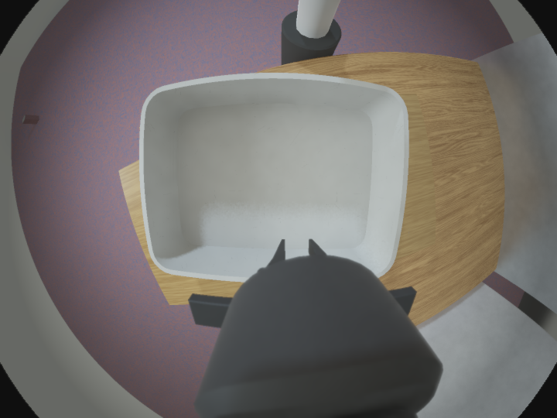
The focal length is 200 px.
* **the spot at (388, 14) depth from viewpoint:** 825 millimeters
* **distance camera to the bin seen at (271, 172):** 261 millimeters
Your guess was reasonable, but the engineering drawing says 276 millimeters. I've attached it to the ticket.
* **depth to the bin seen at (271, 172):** 276 millimeters
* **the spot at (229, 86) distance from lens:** 187 millimeters
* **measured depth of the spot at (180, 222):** 293 millimeters
